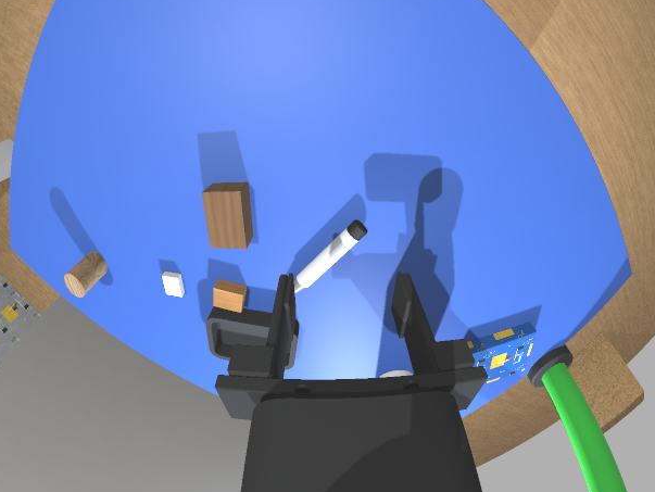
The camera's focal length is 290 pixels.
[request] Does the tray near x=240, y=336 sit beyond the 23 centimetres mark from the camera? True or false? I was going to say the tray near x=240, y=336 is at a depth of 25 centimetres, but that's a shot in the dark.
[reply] True
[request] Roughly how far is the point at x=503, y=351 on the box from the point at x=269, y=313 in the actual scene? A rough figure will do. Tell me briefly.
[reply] My estimate is 31 centimetres.
